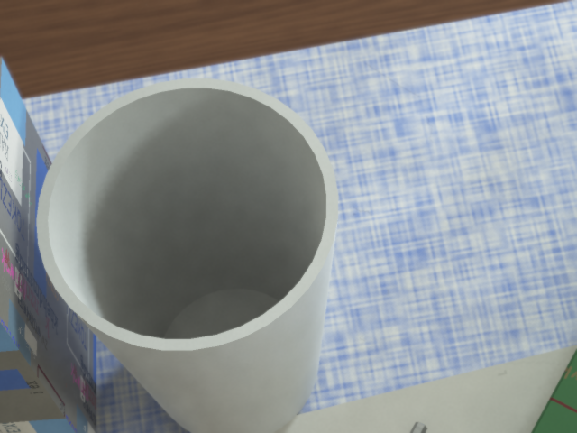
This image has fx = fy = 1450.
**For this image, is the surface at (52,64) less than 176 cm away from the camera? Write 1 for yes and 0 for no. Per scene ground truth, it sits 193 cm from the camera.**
0

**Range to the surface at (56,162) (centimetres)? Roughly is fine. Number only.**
52

